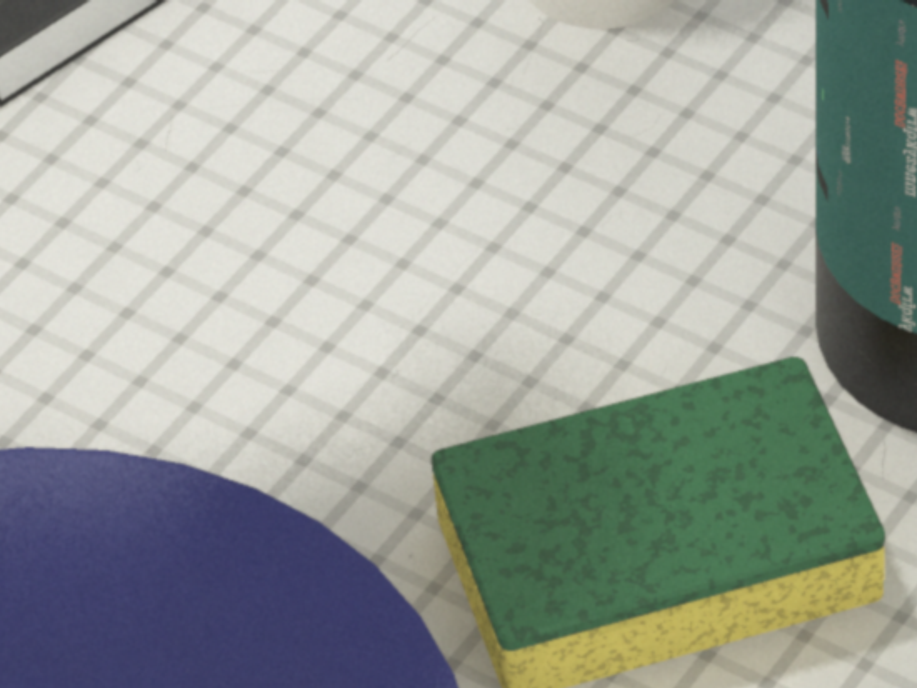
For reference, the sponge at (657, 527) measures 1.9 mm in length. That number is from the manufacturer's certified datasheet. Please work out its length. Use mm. About 106 mm, going by the photo. Is 1.9 mm a typo?
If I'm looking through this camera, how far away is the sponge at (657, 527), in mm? 1022 mm
